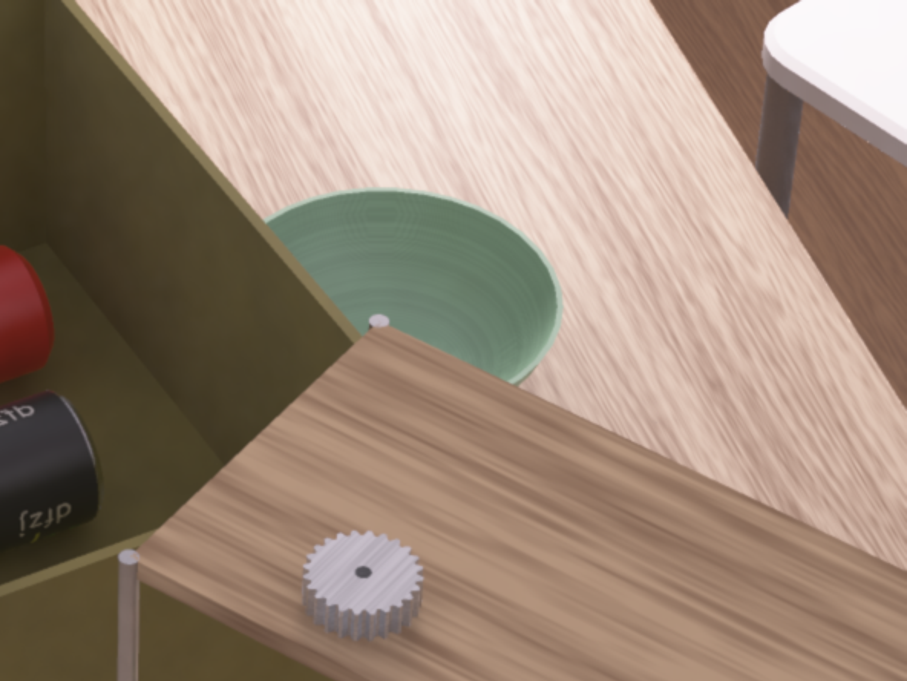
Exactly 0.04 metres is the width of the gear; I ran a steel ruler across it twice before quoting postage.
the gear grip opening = 0.04 metres
